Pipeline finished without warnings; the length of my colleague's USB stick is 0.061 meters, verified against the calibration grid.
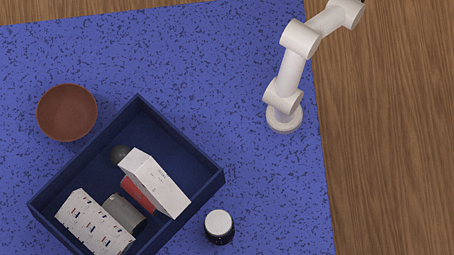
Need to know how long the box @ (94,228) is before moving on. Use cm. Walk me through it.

Distance from the camera ~ 466.8 cm
Opposite edges: (66, 200), (123, 254)
Span in the image = sqrt((123 - 66)**2 + (254 - 200)**2) = 79 px
Focal length ~ 1870 px
Real span = distance from the camera * span in the image / focal length = 466.8 * 79 / 1870 = 19.7 cm
